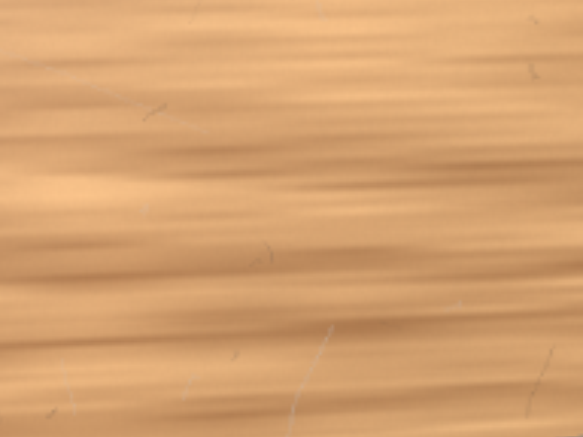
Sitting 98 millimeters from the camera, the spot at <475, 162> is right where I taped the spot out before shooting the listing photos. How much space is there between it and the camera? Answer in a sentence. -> The depth of the spot at <475, 162> is 98 millimeters.
